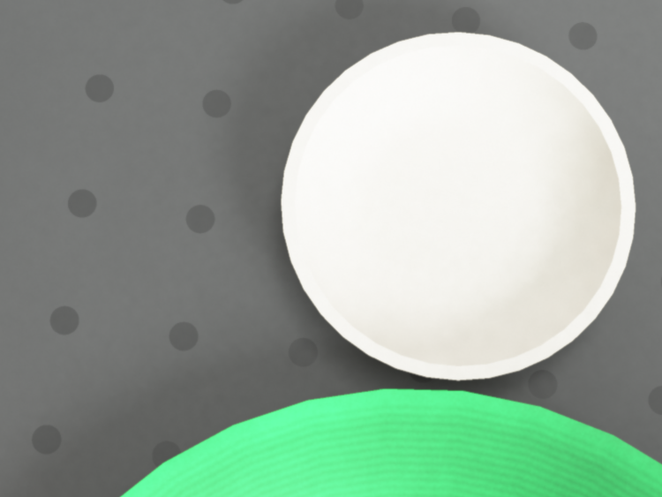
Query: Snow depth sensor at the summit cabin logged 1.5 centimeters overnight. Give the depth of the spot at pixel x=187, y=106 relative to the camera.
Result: 51.6 centimeters
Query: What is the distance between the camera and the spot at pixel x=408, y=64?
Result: 50.6 centimeters
